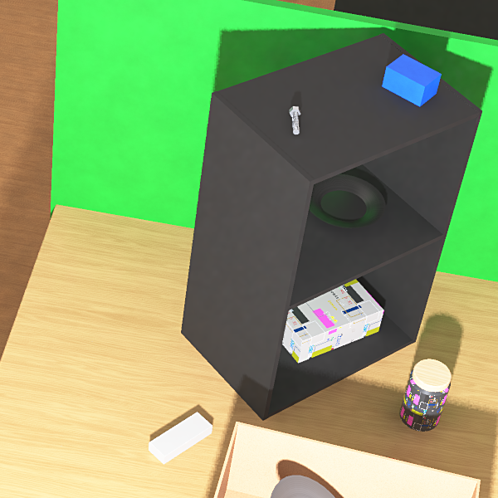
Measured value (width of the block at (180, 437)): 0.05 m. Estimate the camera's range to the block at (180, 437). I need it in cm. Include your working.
Actual span = 5.0 cm (as stated)
Edges: (173, 426), (187, 448)
Apparent span = sqrt((187 - 173)**2 + (448 - 426)**2) = 26 px
Focal length ~ 1420 px
Distance = focal length * actual span / apparent span = 1420 * 5.0 / 26 = 273.1 cm
